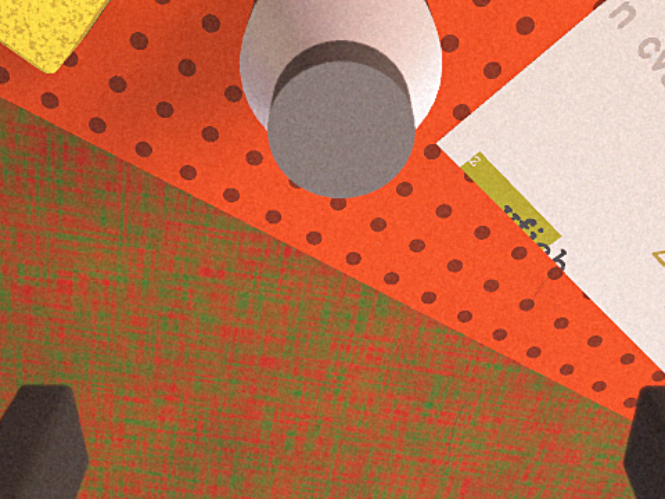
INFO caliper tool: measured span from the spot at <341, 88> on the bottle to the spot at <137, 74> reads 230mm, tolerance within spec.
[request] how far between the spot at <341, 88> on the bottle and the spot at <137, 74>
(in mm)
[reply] 230mm
